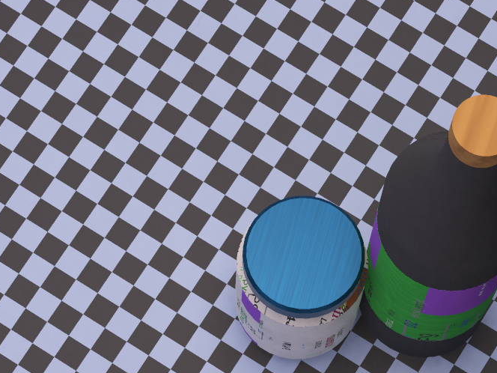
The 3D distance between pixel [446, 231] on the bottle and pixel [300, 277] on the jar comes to 12.9cm.
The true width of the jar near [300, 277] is 7.1cm.
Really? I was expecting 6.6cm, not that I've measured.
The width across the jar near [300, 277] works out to 7.1cm.
